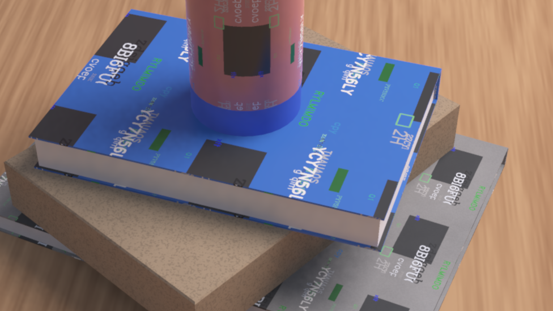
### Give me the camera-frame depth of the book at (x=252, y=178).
0.477 m

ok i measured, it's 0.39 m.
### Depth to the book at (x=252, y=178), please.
0.39 m

